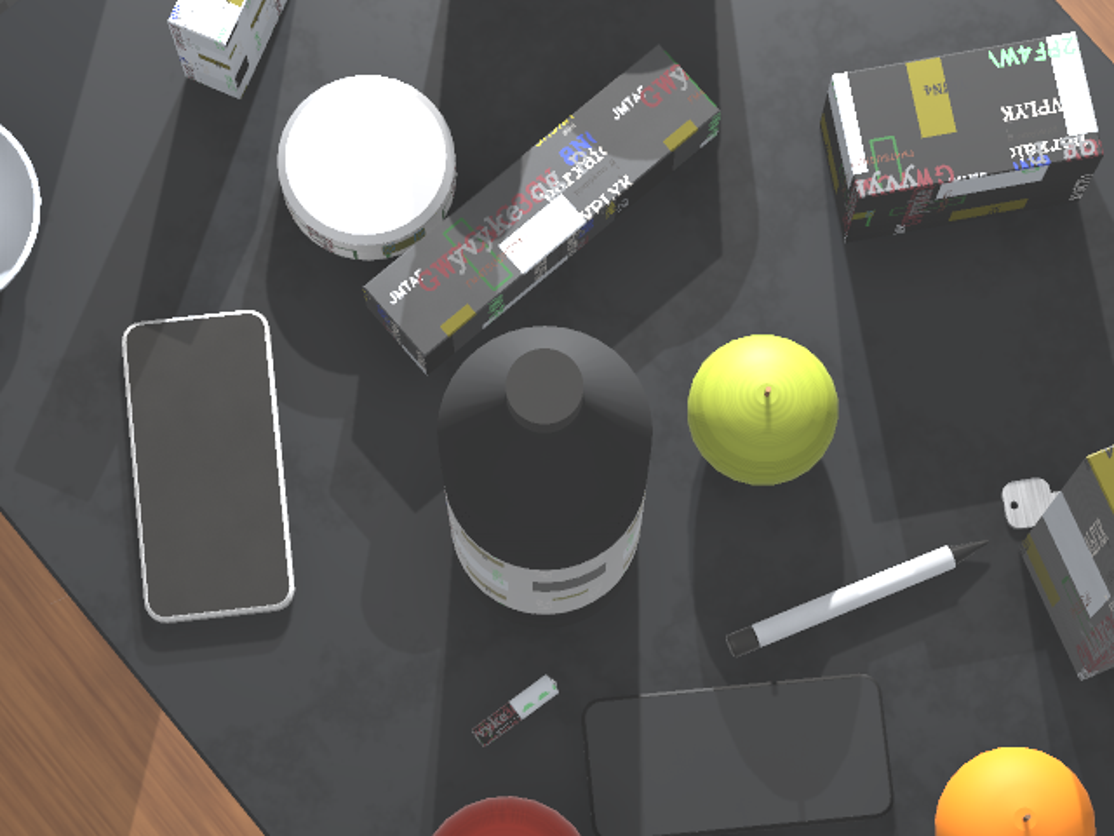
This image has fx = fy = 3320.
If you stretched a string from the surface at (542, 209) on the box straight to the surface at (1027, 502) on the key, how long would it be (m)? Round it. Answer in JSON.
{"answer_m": 0.3}
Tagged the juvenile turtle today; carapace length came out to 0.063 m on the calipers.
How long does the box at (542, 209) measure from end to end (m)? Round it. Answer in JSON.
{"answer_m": 0.2}
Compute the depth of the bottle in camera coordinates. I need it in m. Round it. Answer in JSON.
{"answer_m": 1.3}
